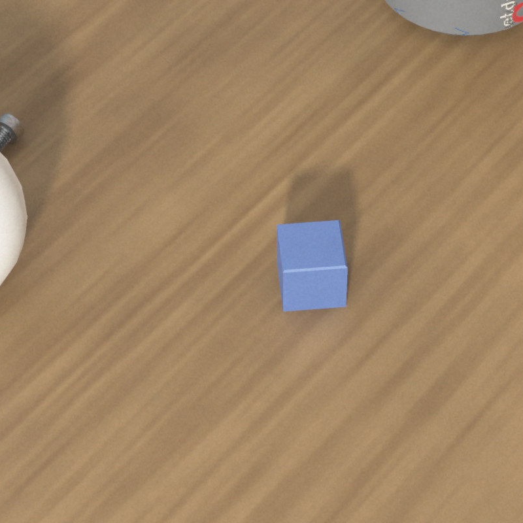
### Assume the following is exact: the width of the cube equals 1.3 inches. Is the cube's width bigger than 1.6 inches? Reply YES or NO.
NO

